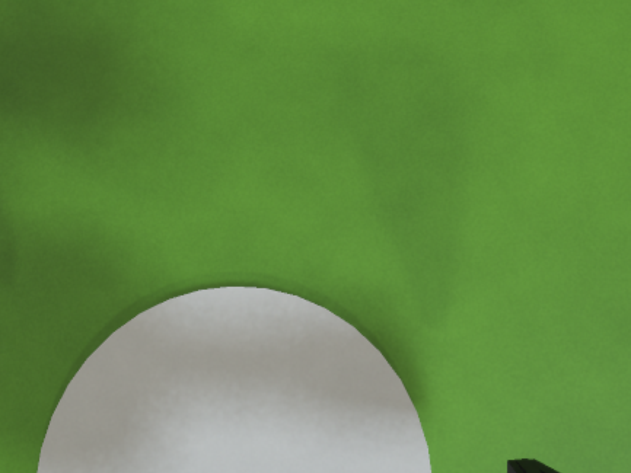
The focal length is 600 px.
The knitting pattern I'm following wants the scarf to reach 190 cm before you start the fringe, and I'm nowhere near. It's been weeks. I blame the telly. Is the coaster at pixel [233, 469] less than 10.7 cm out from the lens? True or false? false
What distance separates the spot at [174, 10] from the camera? 18.4 cm
